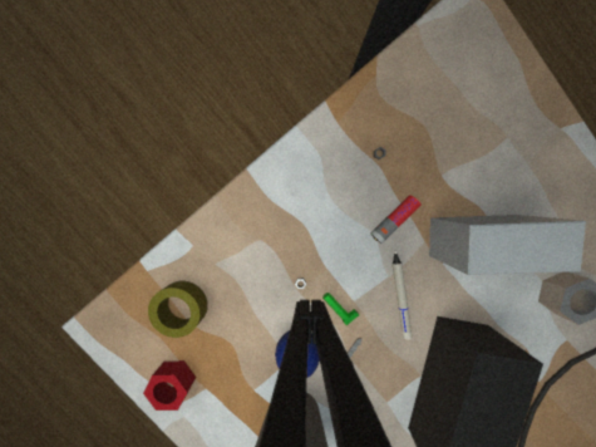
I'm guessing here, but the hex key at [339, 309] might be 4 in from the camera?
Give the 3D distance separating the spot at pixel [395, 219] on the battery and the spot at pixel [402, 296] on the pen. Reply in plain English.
The spot at pixel [395, 219] on the battery and the spot at pixel [402, 296] on the pen are 3 in apart.

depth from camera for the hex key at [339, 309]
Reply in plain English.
The hex key at [339, 309] sits 9 in from the camera.

